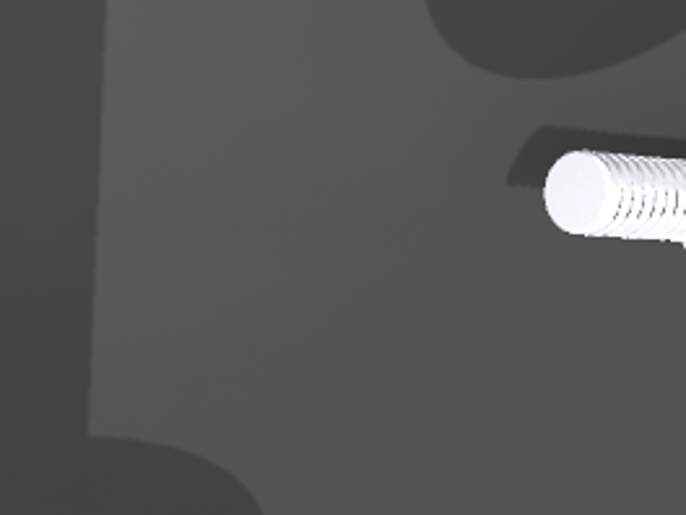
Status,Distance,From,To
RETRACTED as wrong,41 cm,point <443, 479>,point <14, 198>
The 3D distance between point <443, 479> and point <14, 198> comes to 11.3 cm.
